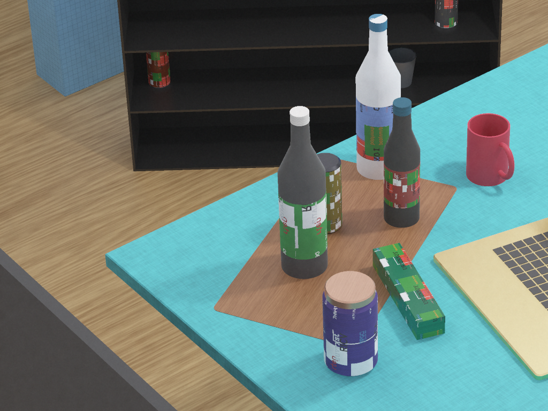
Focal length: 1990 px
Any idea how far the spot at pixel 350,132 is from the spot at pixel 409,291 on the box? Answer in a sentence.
A string stretched from the spot at pixel 409,291 on the box to the spot at pixel 350,132 would measure 1.77 m.

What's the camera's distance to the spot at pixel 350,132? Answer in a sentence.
The distance between the lens and the spot at pixel 350,132 is 4.86 m.

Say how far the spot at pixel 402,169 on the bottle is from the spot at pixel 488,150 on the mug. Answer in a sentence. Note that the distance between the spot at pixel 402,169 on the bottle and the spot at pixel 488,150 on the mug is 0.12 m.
Measured point to point, the spot at pixel 402,169 on the bottle and the spot at pixel 488,150 on the mug are 0.12 m apart.

